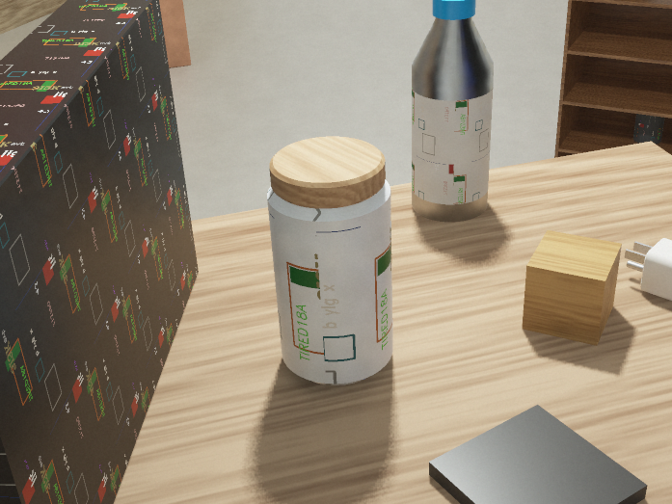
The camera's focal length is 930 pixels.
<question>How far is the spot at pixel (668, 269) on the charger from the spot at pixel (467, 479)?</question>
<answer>Around 22 cm</answer>
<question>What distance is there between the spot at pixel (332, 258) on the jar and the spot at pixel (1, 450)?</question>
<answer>Around 20.5 cm</answer>
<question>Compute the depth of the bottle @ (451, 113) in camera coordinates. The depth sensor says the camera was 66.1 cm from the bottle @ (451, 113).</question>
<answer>66.1 cm</answer>
